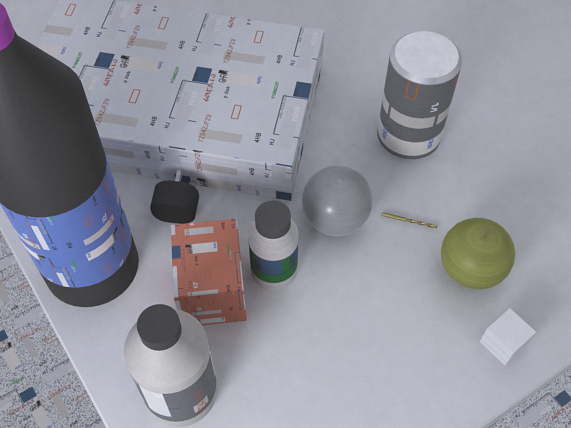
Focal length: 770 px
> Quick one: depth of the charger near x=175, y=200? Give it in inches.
28 inches
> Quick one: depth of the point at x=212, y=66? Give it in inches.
31 inches
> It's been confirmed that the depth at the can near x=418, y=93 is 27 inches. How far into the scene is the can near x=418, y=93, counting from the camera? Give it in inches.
27 inches
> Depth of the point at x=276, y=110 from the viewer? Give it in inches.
29 inches
